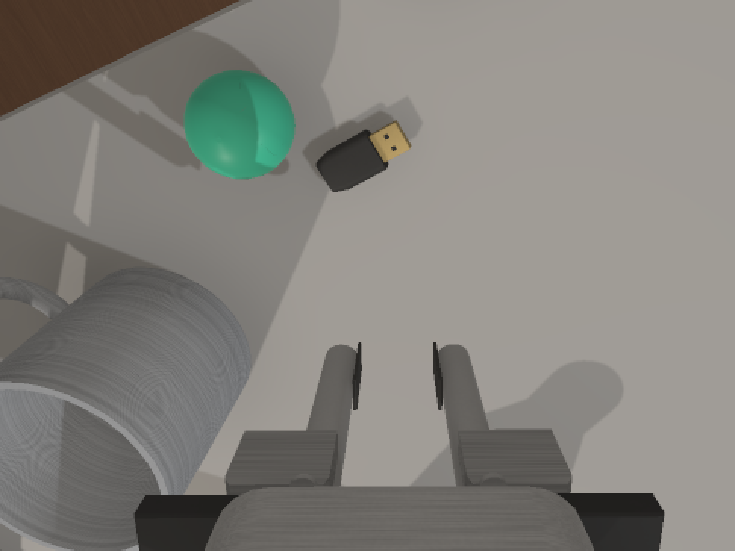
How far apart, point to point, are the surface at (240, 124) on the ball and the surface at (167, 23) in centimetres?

84.8

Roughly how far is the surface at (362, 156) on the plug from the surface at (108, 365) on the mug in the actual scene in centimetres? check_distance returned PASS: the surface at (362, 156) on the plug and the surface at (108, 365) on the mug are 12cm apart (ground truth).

12

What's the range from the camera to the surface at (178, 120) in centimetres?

23.1

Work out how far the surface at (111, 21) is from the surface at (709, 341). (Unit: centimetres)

96.5

